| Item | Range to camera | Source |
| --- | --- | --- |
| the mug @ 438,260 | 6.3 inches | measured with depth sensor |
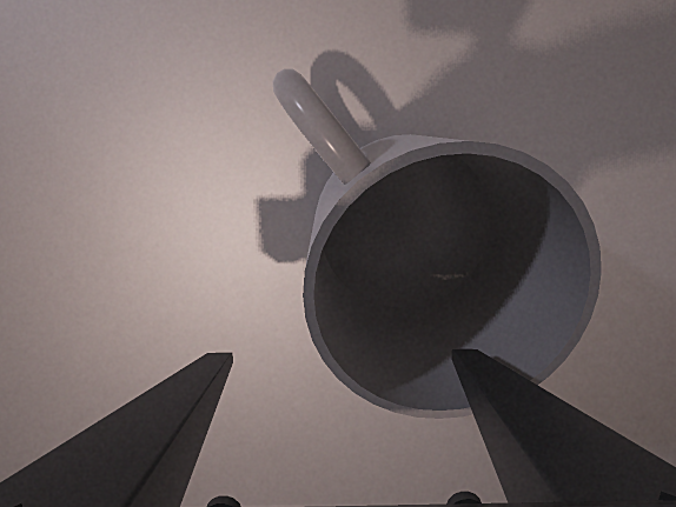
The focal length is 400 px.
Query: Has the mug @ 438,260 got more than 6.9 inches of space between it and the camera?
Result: no
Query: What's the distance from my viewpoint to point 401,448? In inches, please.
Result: The depth is 7.6 inches.
